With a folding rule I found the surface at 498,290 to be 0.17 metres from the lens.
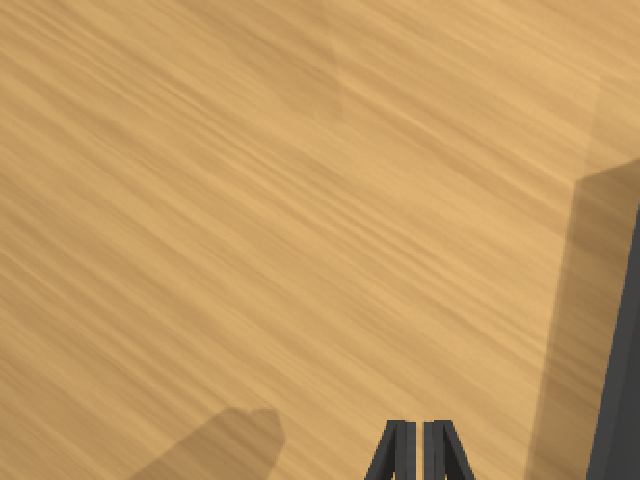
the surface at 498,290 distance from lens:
0.17 metres
